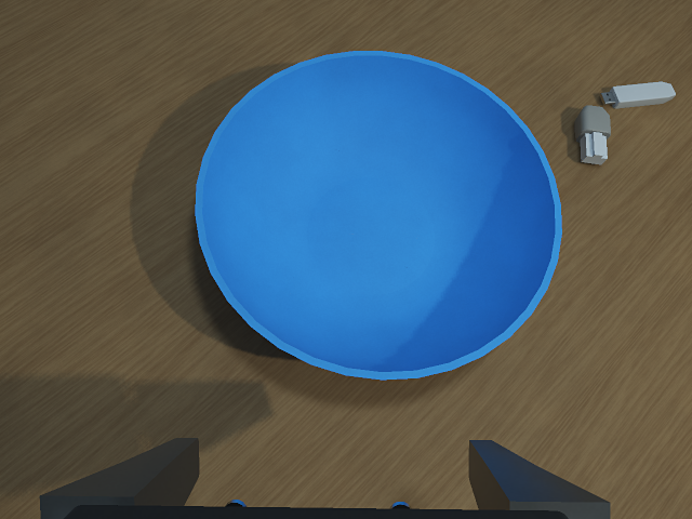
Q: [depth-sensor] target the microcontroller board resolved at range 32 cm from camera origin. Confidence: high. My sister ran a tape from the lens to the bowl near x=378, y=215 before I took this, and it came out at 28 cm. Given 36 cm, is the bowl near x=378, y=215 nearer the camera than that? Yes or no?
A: Yes
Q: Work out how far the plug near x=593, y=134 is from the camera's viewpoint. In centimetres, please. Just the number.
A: 29.9
